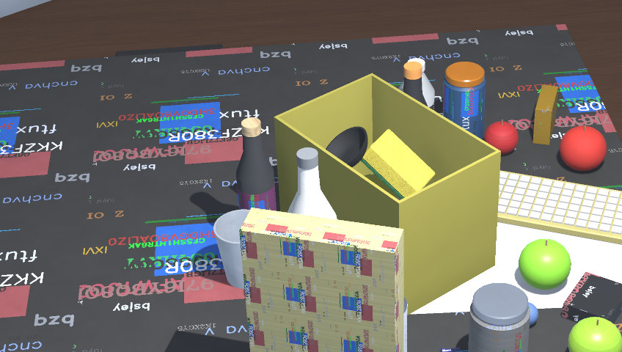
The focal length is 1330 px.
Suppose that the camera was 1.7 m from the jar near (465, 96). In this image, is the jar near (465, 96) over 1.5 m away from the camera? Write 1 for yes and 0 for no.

1

